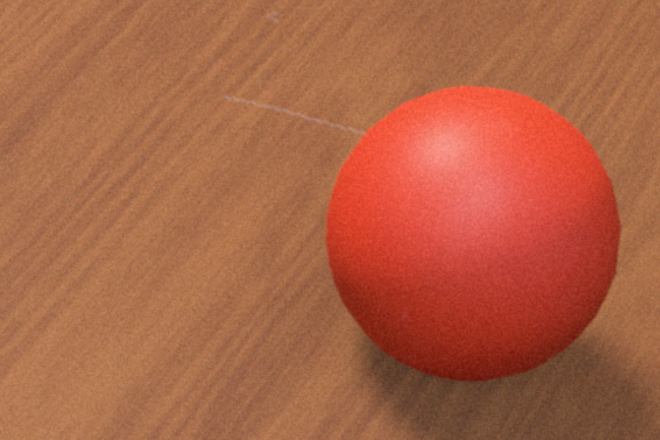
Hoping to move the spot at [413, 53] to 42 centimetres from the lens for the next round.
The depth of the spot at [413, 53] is 56.8 centimetres.
